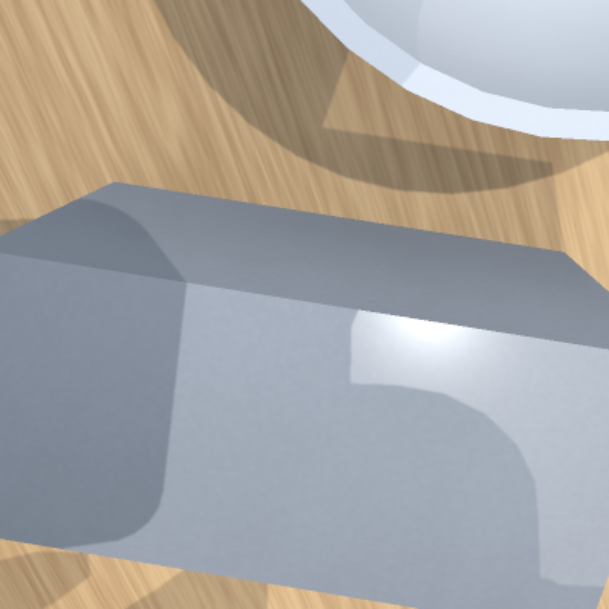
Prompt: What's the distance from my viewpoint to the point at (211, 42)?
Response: 3.7 inches

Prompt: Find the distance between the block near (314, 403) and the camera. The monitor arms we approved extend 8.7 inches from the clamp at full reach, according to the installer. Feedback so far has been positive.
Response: 2.6 inches

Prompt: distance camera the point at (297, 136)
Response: 3.8 inches

